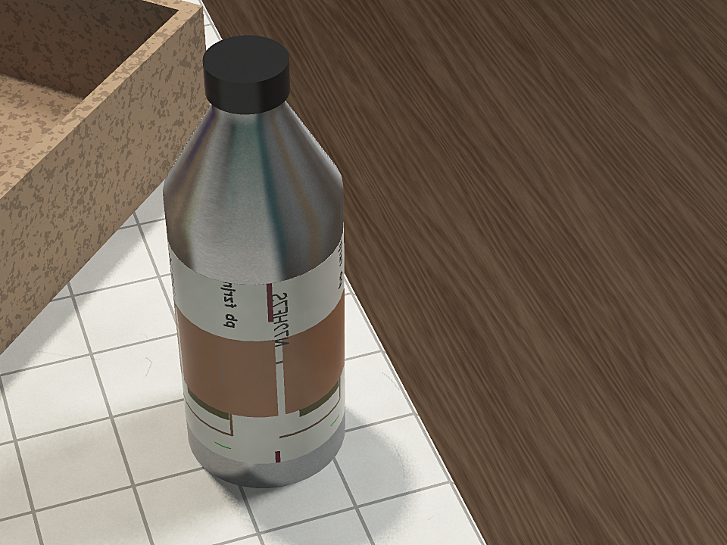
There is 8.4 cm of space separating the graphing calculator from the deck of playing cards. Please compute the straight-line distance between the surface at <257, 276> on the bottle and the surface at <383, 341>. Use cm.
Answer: 140 cm.
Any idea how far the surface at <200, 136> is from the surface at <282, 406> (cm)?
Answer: 11.6 cm.
